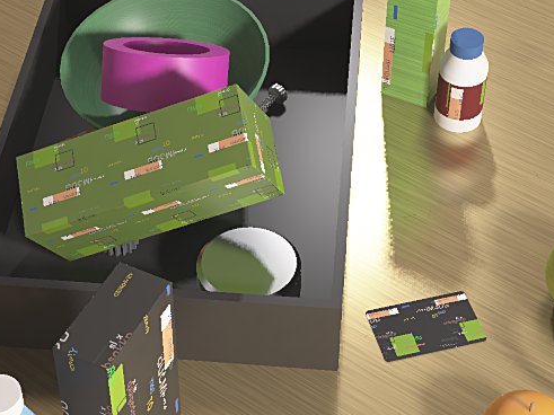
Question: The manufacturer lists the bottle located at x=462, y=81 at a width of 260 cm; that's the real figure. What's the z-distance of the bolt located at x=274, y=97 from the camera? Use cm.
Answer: about 129.5 cm

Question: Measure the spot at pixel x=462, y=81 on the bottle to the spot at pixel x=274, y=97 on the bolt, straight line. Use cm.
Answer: about 17.7 cm

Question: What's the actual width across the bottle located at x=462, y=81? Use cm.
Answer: It looks closer to 4.4 cm, so I'd double-check that 260 cm.

